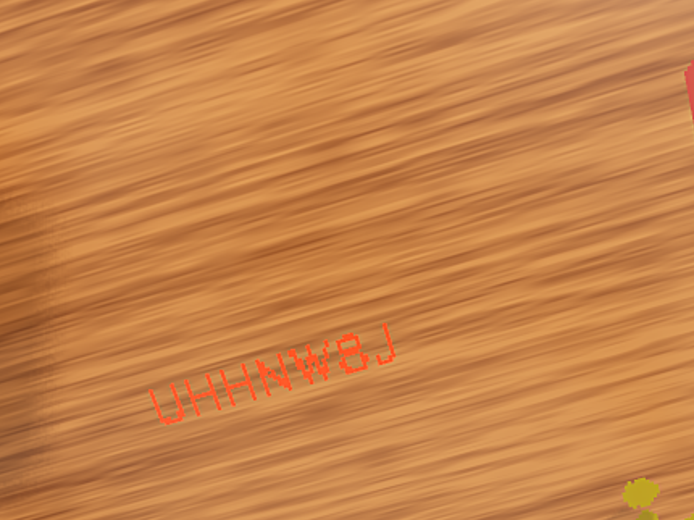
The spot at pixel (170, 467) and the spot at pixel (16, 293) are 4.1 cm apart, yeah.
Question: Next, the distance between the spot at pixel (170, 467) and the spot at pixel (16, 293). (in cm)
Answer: 4.1

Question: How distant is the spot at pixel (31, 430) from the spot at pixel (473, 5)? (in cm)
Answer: 10.4

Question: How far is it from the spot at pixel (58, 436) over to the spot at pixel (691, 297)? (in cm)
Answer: 11.2

